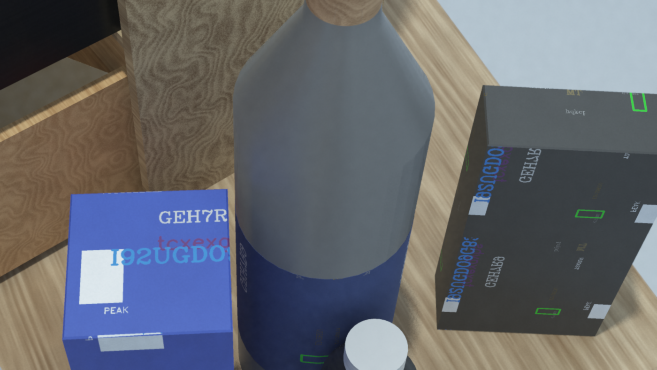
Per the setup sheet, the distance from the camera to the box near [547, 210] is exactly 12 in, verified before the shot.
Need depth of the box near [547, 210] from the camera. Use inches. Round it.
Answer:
12
